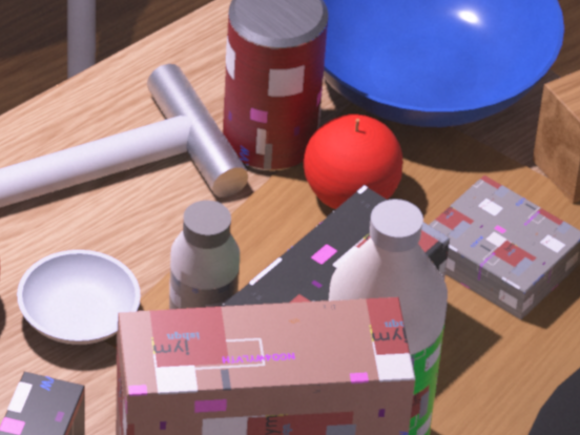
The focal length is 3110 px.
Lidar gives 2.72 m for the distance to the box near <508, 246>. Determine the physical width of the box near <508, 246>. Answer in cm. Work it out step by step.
Depth ~ 272.0 cm (your figure)
Edge pixels: (443, 211), (560, 281)
Size in the image = sqrt((560 - 443)**2 + (281 - 211)**2) = 136 px
Real size = depth * size in the image / focal length = 272.0 * 136 / 3110 = 11.9 cm
